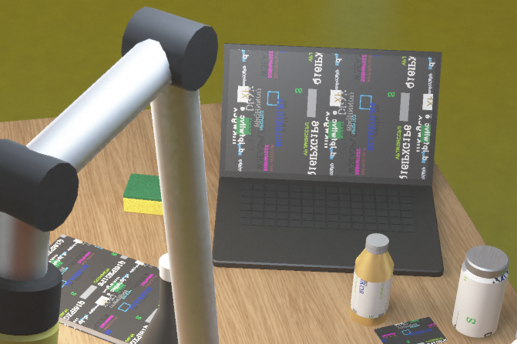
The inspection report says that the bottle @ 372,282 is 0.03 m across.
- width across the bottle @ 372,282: 0.03 m.
